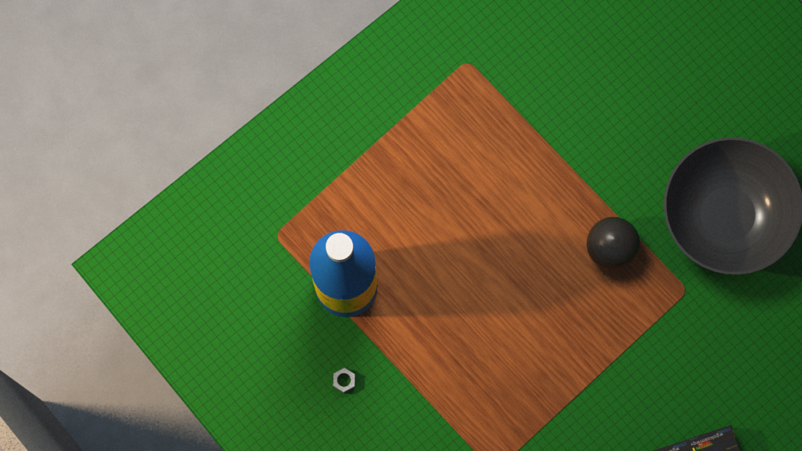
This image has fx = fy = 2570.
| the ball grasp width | 0.06 m |
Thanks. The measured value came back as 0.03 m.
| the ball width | 0.03 m |
